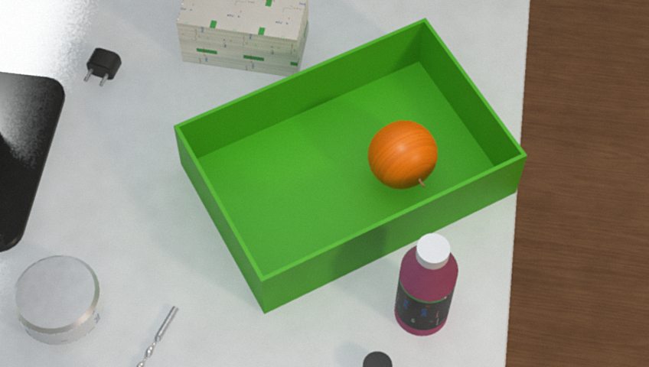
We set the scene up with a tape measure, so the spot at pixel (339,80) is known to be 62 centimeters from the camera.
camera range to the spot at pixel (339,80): 62 centimeters
